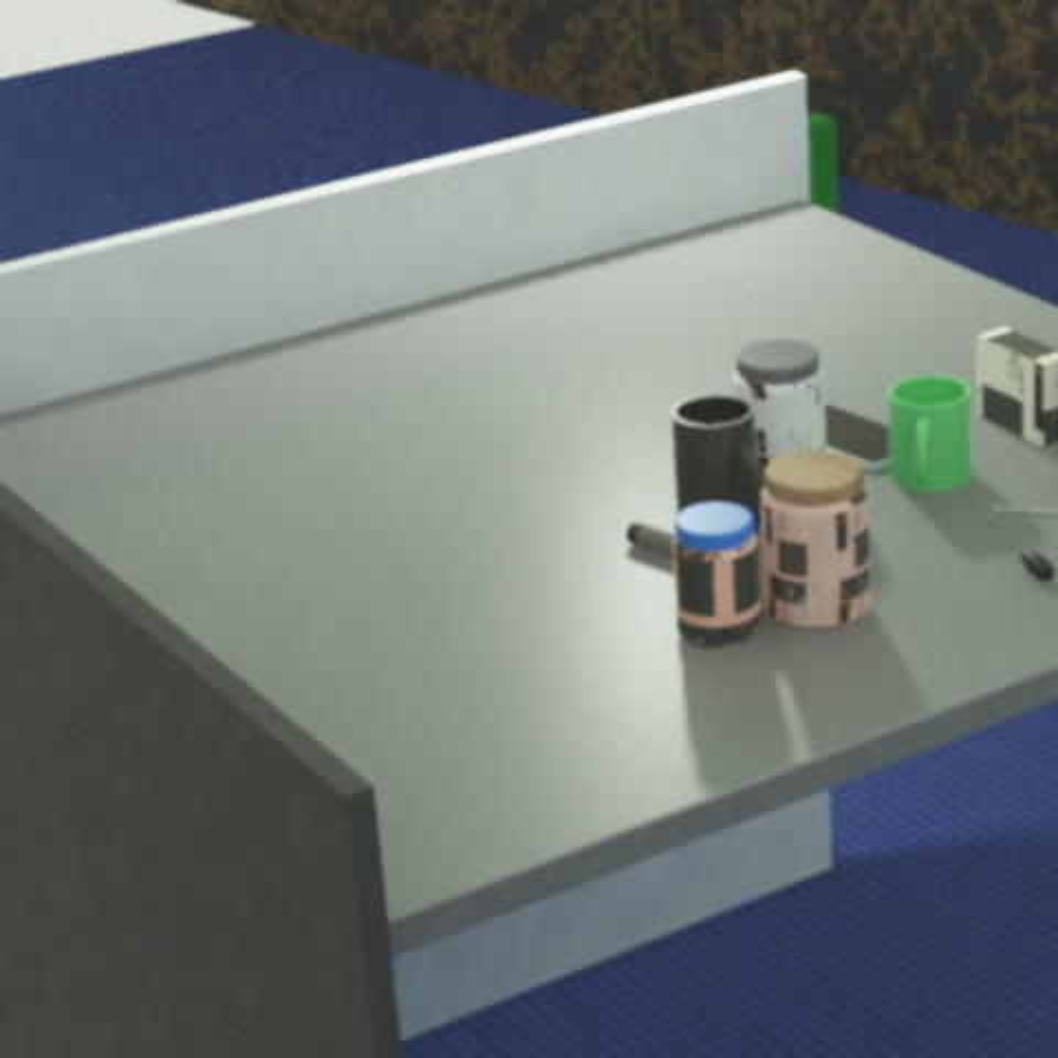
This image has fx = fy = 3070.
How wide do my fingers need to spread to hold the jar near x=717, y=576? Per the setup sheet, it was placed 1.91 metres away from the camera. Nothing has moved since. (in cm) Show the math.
Depth ≈ 191.0 cm (from the question)
Endpoints: (676, 577), (757, 573)
Apparent size = √((757 - 676)² + (577 - 573)²) = 81 px
Physical size = depth × apparent size / focal length = 191.0 × 81 / 3070 = 5.0 cm
